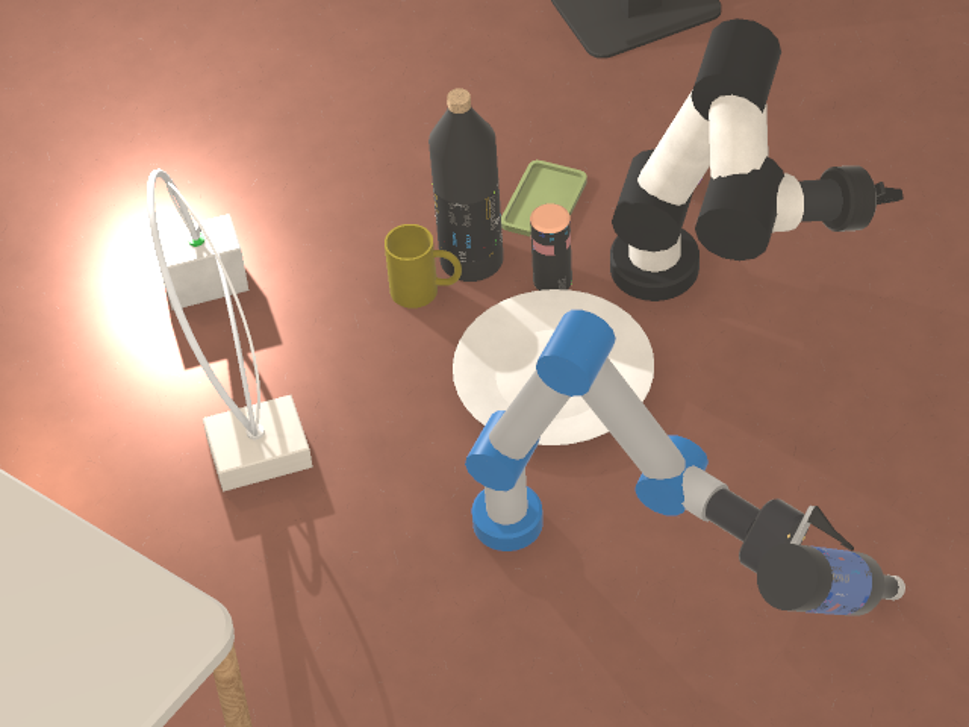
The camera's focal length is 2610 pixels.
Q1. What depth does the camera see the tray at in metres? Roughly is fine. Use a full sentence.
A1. The camera depth at the tray is 3.7m.

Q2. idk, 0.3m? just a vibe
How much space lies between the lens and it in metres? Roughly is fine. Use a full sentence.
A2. The tray has a depth from the camera of 3.7m.

